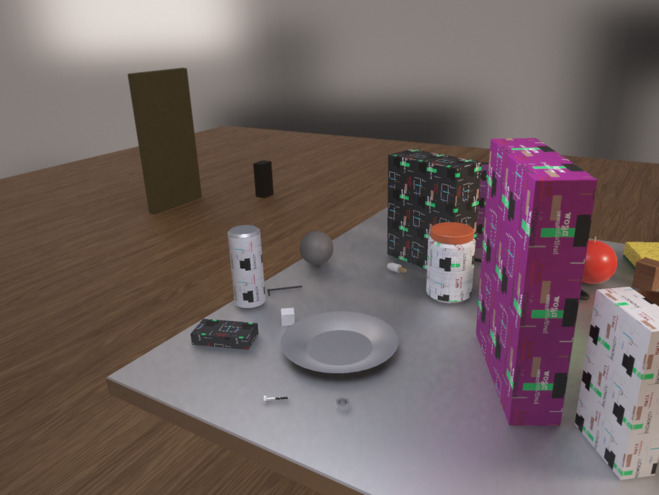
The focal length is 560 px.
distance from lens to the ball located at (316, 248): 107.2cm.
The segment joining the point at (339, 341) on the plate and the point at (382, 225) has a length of 52.5cm.
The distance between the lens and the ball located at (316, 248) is 107.2cm.
